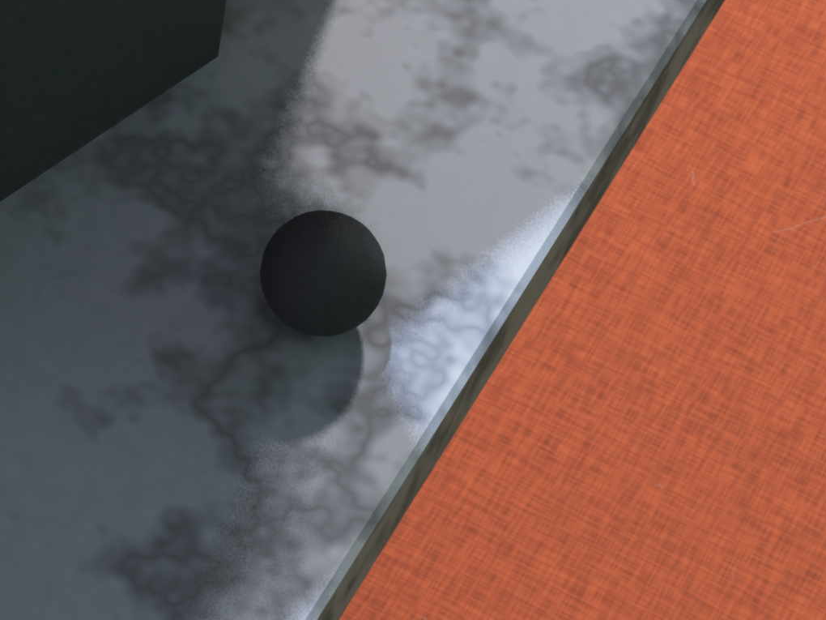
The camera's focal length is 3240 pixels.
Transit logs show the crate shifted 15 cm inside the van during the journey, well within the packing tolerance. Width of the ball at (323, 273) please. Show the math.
Depth ≈ 79.7 cm
Edge pixels: (260, 273), (385, 273)
Size in the image = 385 − 260 = 125 px
True size = depth × size in the image ÷ focal length = 79.7 × 125 ÷ 3240 = 3.1 cm
